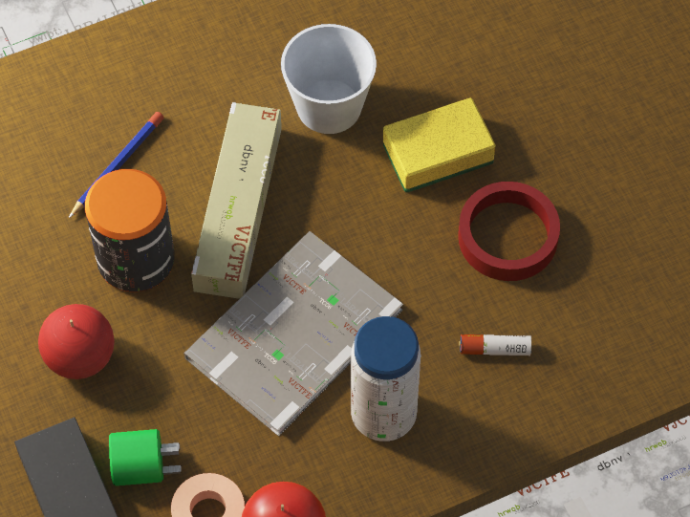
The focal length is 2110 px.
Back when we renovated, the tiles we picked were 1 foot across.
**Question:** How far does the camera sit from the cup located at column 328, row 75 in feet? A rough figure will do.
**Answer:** roughly 7 feet

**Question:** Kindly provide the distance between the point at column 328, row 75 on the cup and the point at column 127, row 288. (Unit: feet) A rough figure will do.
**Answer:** roughly 1 foot

